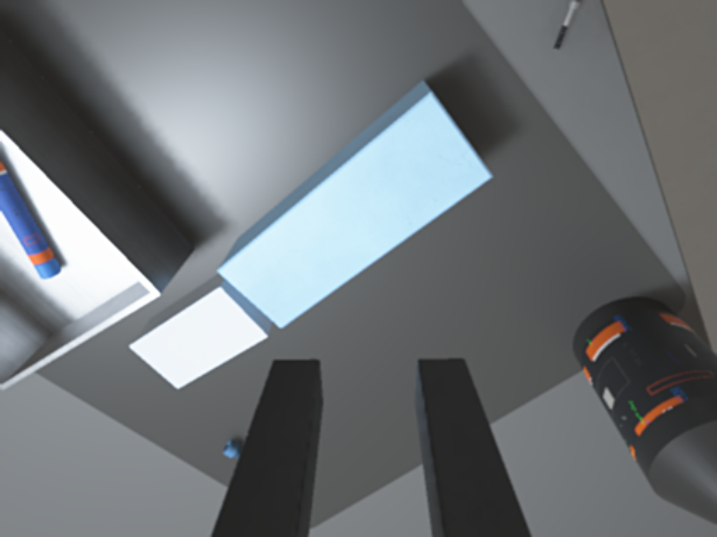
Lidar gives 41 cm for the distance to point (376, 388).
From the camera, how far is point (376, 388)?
The depth is 41 cm.
